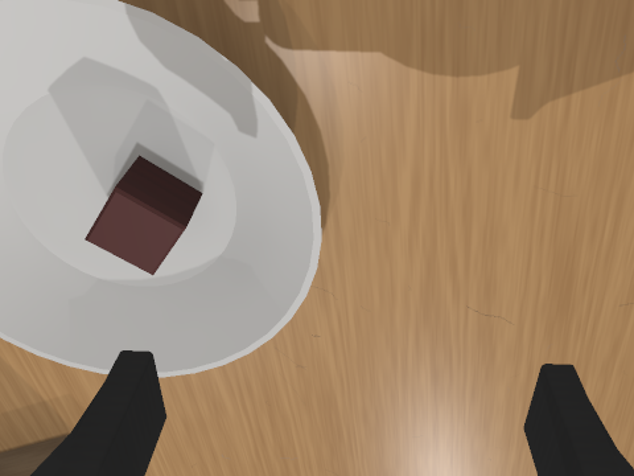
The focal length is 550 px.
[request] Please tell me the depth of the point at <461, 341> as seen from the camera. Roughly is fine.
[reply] 26 centimetres.
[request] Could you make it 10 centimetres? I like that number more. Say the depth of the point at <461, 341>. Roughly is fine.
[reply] Its depth is about 26 centimetres.
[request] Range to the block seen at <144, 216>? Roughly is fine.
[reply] Its depth is about 20 centimetres.
